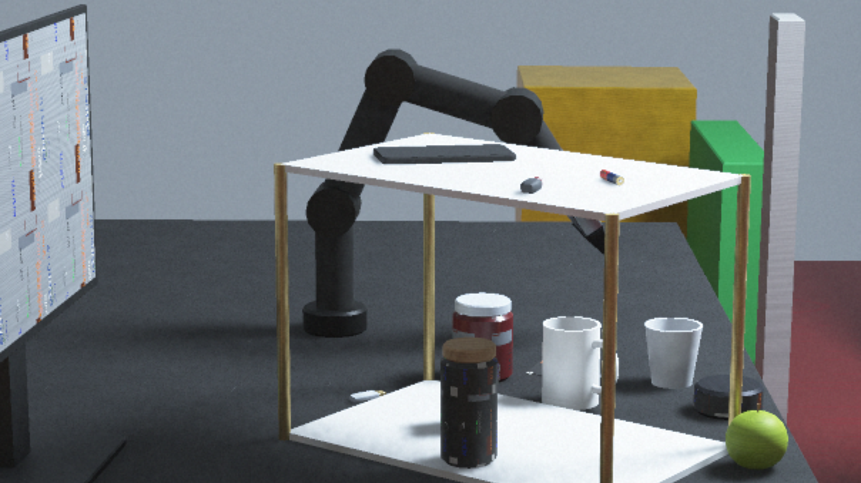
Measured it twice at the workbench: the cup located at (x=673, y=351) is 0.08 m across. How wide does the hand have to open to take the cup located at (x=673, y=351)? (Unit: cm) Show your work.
Real size ≈ 8.0 cm, as given
No estimate is needed, so the answer is 8.0 cm.
